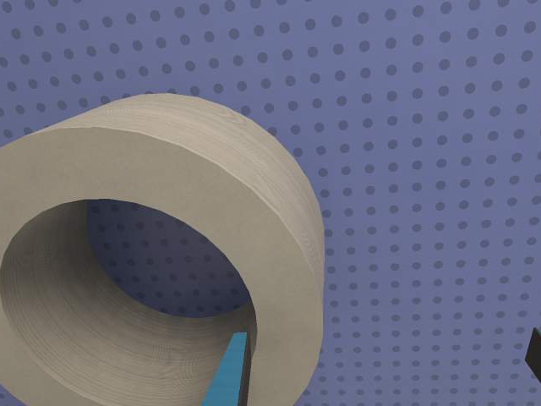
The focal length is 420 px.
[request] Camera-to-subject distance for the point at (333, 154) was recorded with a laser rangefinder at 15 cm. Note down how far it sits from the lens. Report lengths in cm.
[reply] 15
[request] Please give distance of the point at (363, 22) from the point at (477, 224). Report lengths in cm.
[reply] 8.3
